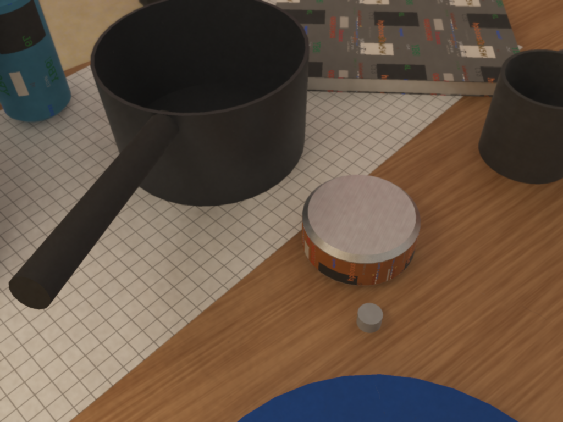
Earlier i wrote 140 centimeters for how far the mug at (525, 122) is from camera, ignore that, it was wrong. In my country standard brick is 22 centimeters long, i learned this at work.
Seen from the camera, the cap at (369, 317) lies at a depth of 39.1 centimeters.
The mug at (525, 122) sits 44.9 centimeters from the camera.
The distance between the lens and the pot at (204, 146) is 42.5 centimeters.
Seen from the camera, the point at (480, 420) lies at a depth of 33.7 centimeters.
